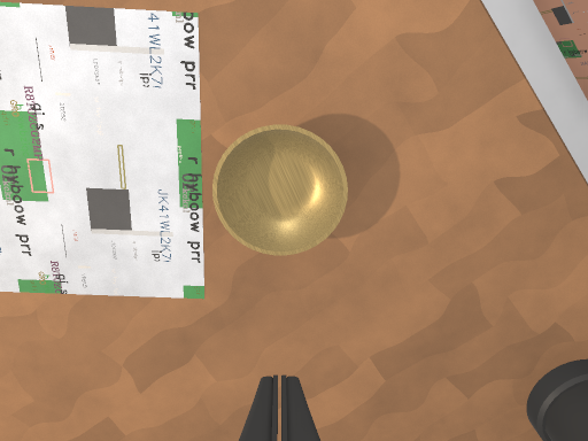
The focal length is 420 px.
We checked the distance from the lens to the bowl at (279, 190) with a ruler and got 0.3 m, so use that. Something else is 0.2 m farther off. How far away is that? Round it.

It works out to 0.5 m.

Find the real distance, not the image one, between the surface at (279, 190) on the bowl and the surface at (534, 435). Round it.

Straight line: 0.33 m.

